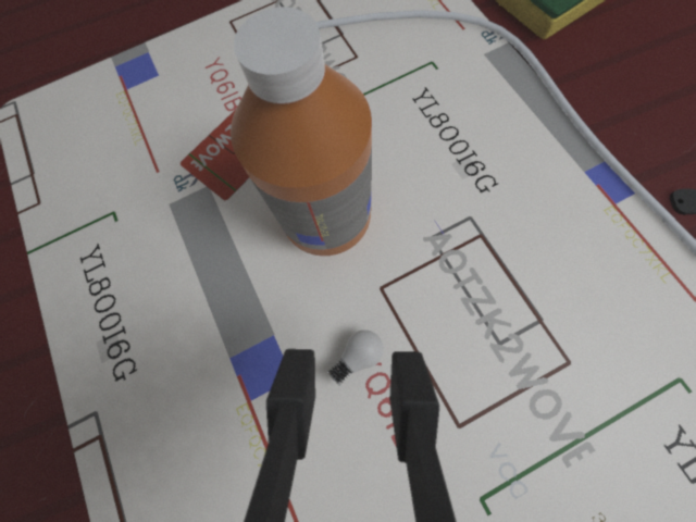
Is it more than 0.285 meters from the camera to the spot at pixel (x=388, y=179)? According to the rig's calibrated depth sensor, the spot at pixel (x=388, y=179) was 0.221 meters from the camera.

No.

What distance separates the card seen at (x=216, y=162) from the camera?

0.232 meters.

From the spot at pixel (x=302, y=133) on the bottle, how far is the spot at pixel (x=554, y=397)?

0.179 meters.

